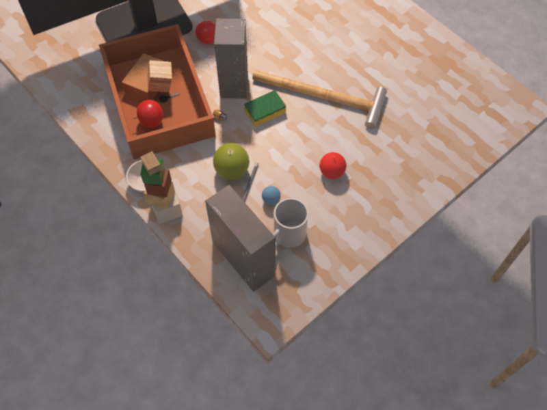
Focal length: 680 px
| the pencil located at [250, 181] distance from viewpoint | 1.53 metres |
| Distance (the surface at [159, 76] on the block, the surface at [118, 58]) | 0.18 metres |
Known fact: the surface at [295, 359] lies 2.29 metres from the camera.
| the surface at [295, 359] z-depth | 2.29 metres |
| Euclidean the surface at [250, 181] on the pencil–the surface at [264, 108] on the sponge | 0.19 metres |
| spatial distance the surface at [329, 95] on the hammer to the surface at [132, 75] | 0.48 metres |
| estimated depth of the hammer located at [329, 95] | 1.64 metres |
